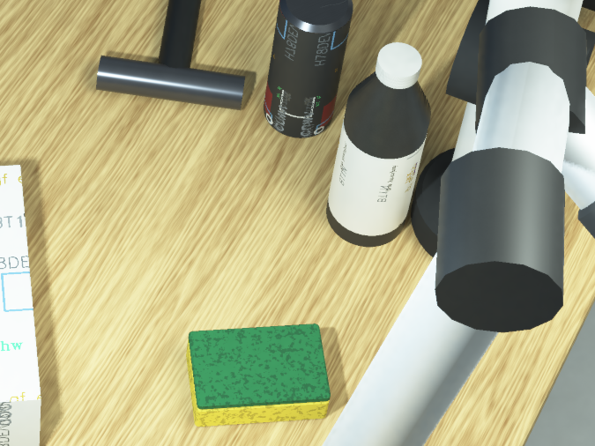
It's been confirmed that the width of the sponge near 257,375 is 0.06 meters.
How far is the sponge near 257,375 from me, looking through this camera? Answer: Approx. 1.49 meters
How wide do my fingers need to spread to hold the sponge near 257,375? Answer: 0.06 meters
